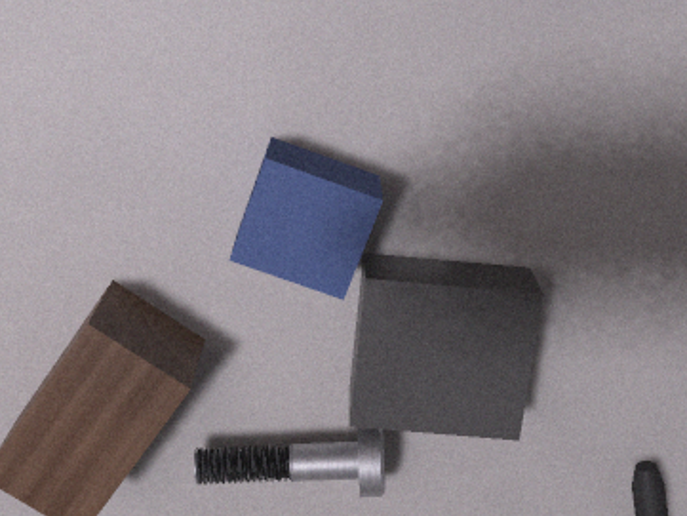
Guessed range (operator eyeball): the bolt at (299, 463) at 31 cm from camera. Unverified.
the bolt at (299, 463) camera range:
34.4 cm.
